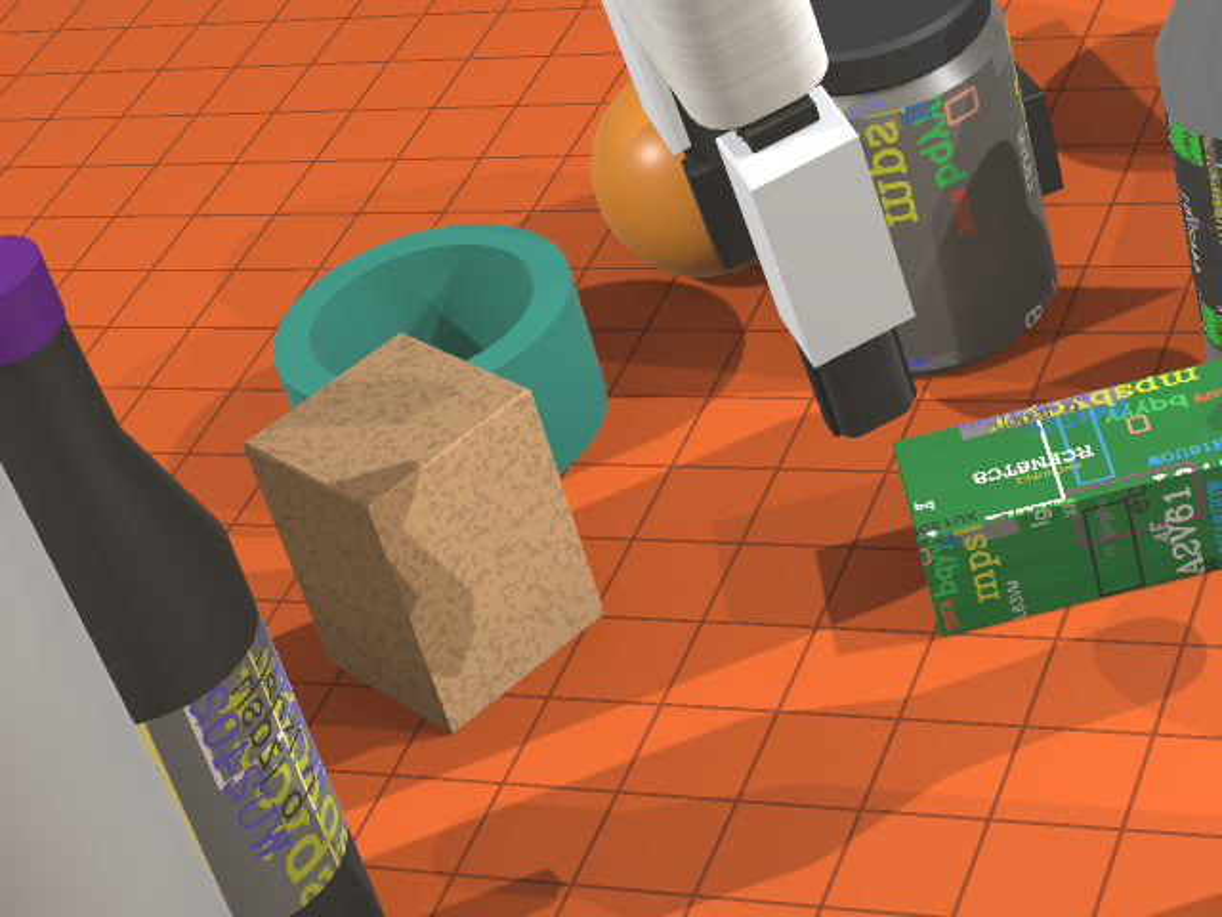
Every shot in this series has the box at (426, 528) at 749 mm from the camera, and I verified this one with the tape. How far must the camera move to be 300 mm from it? 449 mm
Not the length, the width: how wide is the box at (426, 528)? 73 mm
